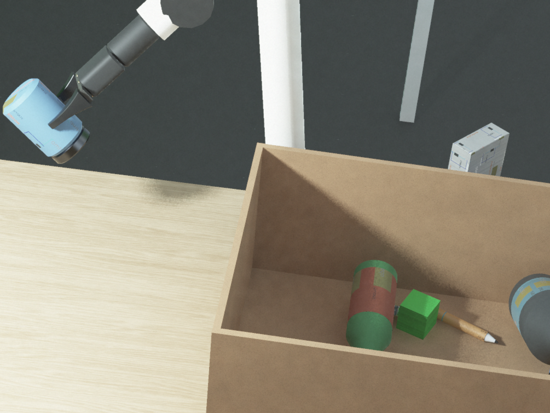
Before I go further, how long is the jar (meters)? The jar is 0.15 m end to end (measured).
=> It's 0.15 m, as stated.
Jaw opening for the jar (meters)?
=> 0.08 m wide.
